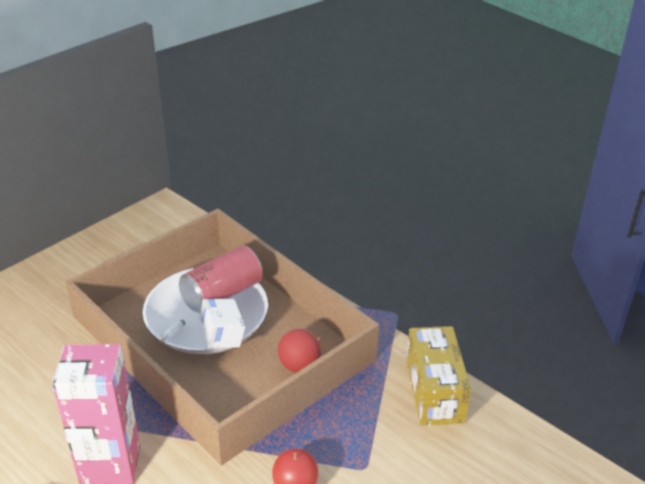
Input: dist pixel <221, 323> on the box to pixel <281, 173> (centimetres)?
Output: 183.3
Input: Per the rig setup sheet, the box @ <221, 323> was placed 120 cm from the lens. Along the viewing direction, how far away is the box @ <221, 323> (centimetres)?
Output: 120
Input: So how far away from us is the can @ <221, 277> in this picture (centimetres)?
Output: 126.4
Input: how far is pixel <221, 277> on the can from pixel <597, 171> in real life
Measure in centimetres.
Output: 148.4
